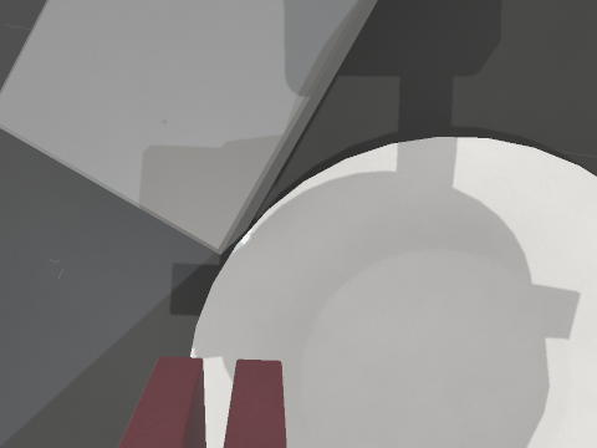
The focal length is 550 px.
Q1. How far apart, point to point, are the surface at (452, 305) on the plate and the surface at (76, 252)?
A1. Close to 11.9 centimeters.

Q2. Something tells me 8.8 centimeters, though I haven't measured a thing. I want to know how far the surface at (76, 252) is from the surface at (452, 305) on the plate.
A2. ~11.9 centimeters

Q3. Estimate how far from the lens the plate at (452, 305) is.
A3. Around 16.9 centimeters.

